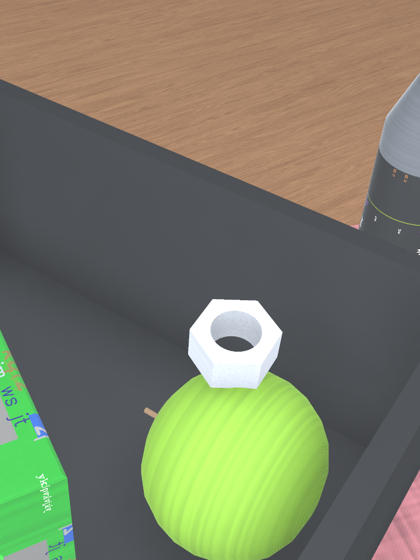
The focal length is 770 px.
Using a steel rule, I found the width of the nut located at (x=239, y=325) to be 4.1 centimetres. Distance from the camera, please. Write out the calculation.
Real size ≈ 4.1 cm (given)
Endpoints: (189, 342), (279, 345)
Size in the image = √((279 - 189)² + (345 - 342)²) = 90 px
Depth = focal length · real size / size in the image = 770 · 4.1 / 90 = 35.1 cm
